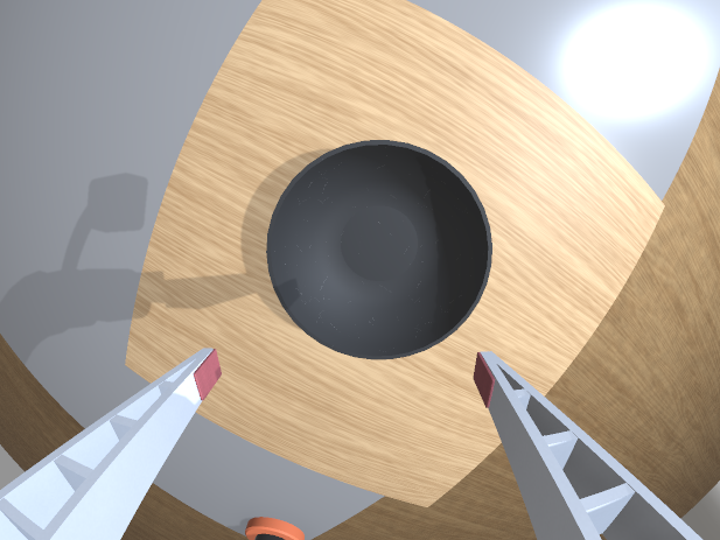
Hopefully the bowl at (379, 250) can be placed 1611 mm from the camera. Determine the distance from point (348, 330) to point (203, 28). 280 mm
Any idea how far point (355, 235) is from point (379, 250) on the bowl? 22 mm
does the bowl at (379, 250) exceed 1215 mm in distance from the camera no
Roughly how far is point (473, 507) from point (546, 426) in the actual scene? 1691 mm
